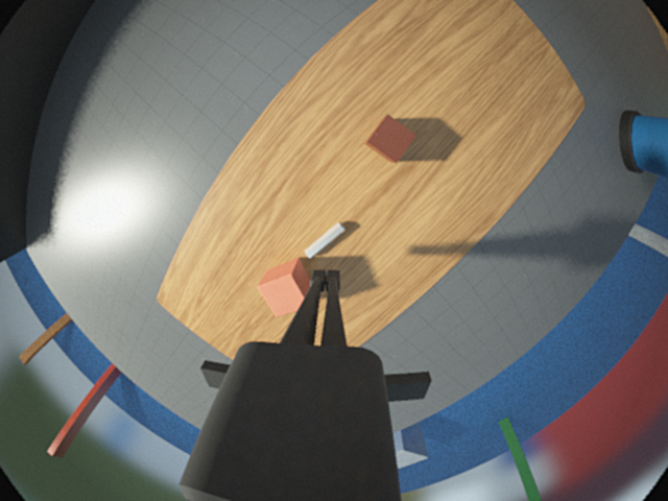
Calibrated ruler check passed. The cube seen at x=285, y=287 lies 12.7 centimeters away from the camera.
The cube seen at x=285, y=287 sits 12.7 centimeters from the camera.
